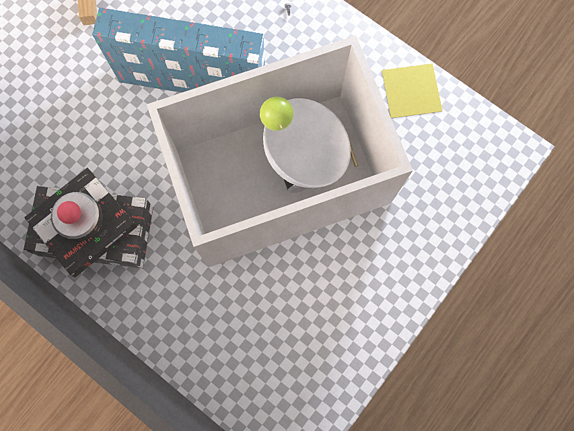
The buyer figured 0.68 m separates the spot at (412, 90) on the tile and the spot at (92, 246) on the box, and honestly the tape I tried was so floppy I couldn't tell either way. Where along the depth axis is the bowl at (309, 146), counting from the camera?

Approx. 1.248 m.

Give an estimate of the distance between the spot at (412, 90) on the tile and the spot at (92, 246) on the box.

Approx. 0.707 m.

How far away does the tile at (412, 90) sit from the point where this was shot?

Approx. 1.326 m.

